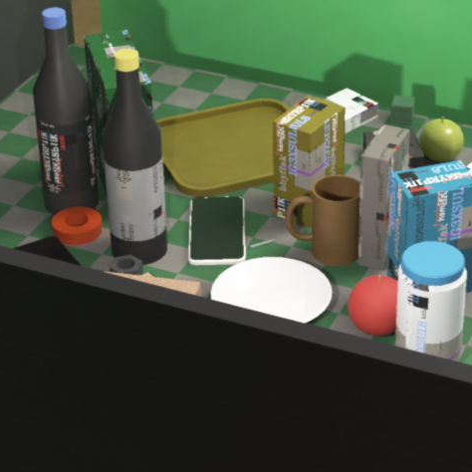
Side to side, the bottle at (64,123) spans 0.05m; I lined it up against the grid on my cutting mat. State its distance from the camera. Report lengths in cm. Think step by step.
True size = 5.0 cm (as stated)
Opposite edges: (35, 112), (90, 108)
Size in the image = sqrt((90 - 35)^2 + (112 - 108)^2) = 55 px
Focal length: about 1550 px
Distance = focal length * true size / size in the image = 1550 * 5.0 / 55 = 140.9 cm
